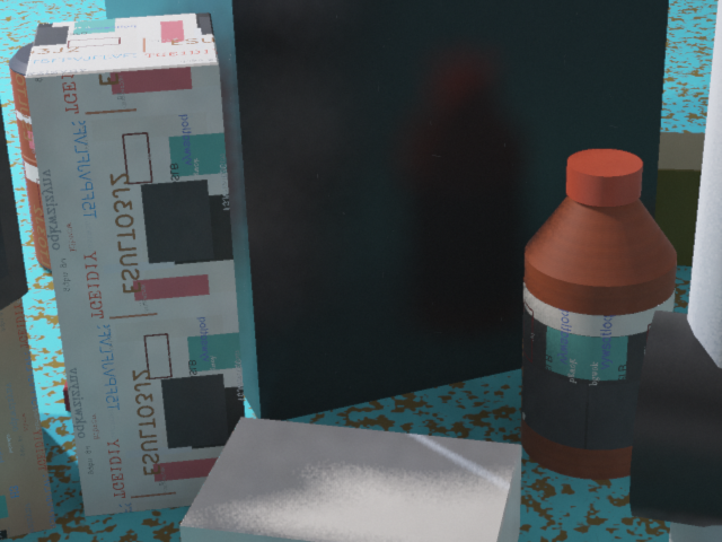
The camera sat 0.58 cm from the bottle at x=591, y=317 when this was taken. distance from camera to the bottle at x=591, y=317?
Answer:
About 0.576 m, going by the photo. Is 0.58 cm a typo?
